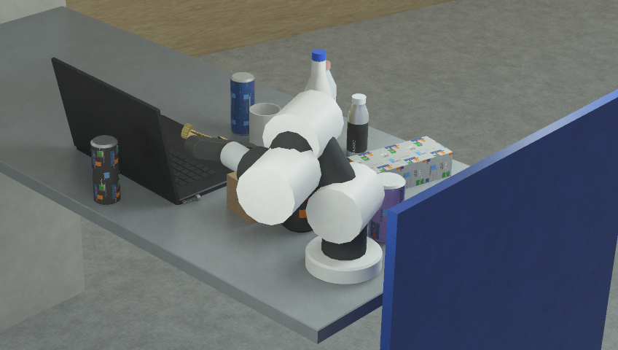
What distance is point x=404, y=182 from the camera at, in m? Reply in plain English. About 2.43 meters from the camera.
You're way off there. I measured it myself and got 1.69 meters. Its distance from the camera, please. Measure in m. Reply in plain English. The camera is 1.69 meters from point x=404, y=182.
